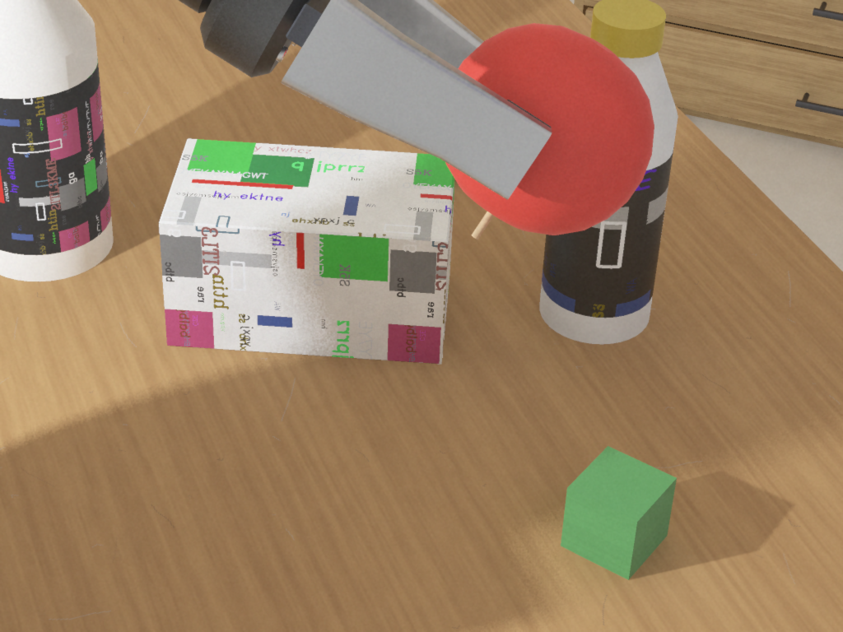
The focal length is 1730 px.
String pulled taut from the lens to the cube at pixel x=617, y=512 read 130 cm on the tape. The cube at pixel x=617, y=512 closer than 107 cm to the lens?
No
